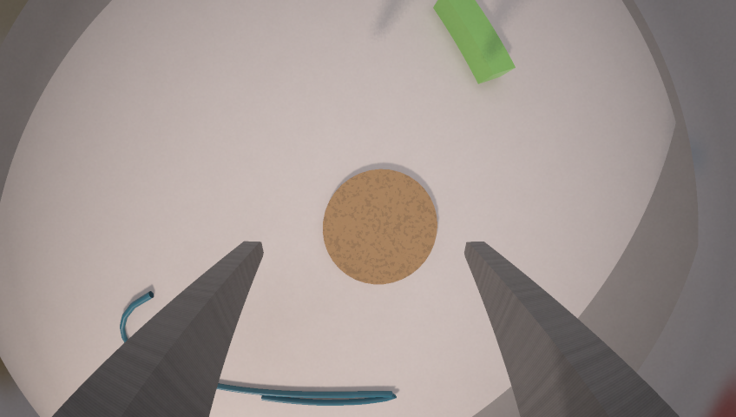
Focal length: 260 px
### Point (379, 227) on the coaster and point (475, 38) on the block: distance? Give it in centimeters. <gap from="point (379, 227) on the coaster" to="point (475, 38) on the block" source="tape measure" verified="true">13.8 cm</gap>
13.8

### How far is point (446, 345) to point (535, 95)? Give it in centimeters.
20.8

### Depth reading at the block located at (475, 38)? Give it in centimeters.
13.7

